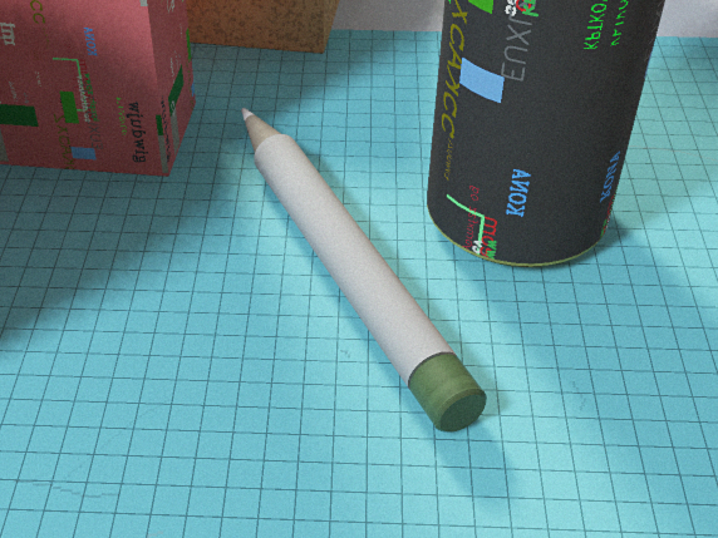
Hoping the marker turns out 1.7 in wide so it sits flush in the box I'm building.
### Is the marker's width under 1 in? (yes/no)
Yes

